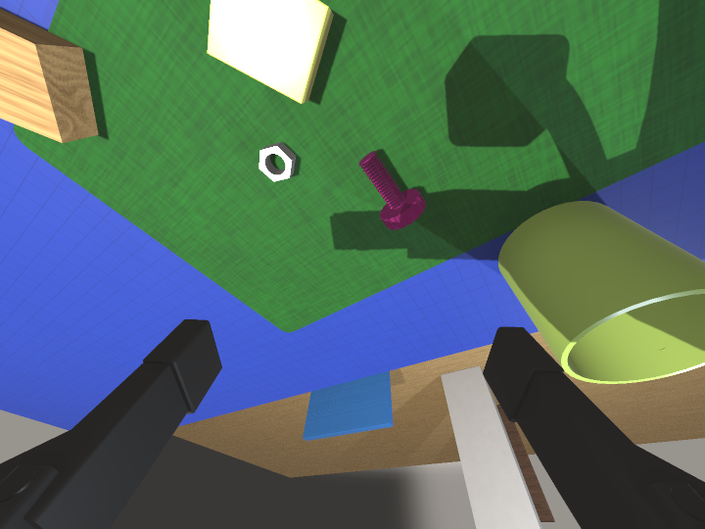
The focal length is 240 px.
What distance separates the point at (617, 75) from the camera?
Maybe 4.8 in.

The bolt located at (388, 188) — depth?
About 5.7 in from the camera.

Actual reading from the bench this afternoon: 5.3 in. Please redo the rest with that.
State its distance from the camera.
According to the information above, 5.3 in.

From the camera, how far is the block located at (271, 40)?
3.9 in.

